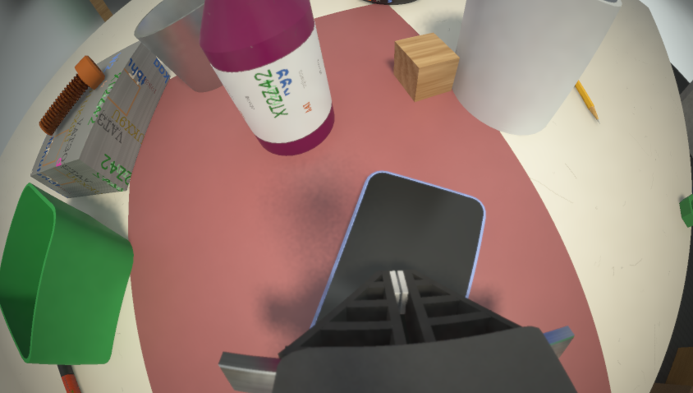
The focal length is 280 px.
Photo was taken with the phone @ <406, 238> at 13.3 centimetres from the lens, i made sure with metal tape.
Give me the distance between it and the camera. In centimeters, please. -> 13.3cm
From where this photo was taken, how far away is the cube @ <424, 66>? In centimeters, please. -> ~14.8cm
